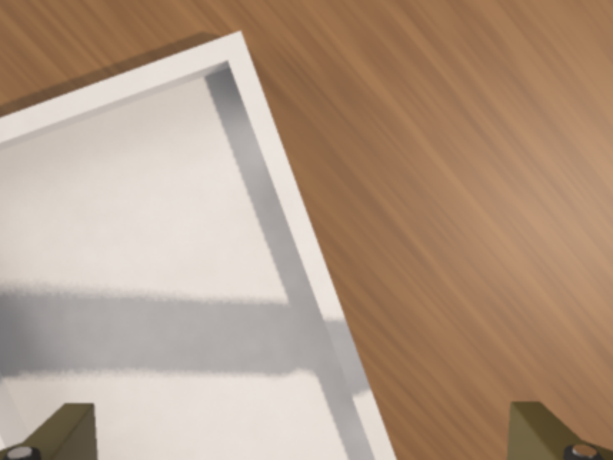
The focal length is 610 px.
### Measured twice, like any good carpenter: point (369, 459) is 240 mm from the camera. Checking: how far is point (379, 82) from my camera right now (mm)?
224 mm

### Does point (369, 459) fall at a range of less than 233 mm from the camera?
no

